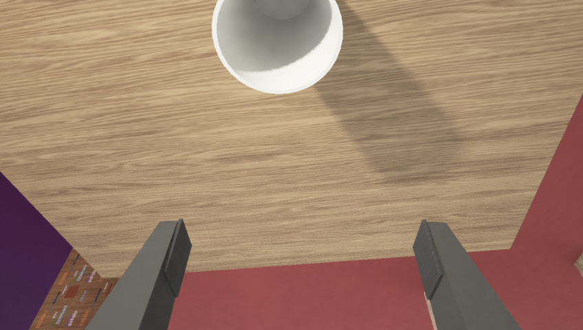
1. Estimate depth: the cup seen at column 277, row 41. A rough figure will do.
30 centimeters.
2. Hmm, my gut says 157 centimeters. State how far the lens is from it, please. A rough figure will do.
30 centimeters.
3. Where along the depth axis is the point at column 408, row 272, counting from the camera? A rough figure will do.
218 centimeters.
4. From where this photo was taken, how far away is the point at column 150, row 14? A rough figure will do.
33 centimeters.
